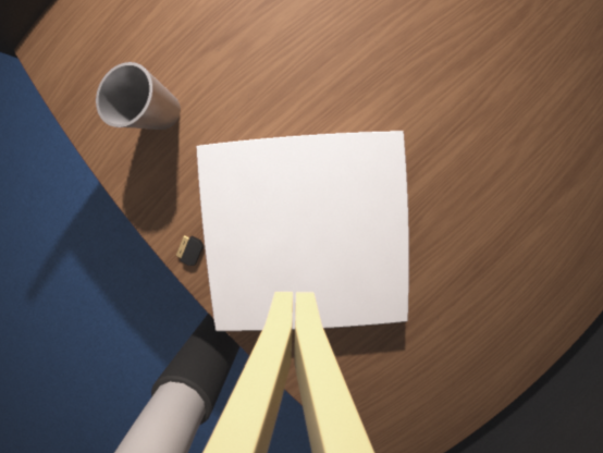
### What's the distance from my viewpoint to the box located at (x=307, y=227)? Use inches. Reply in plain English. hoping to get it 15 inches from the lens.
The scene depth at the box located at (x=307, y=227) is 13.8 inches.

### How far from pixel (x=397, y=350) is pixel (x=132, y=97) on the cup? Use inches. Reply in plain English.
Going straight from pixel (x=132, y=97) on the cup to pixel (x=397, y=350) covers 17.4 inches.

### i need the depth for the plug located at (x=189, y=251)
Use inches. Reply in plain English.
The depth of the plug located at (x=189, y=251) is 15.3 inches.

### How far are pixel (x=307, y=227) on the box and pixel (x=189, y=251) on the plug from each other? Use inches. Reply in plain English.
The 3D distance between pixel (x=307, y=227) on the box and pixel (x=189, y=251) on the plug comes to 5.7 inches.

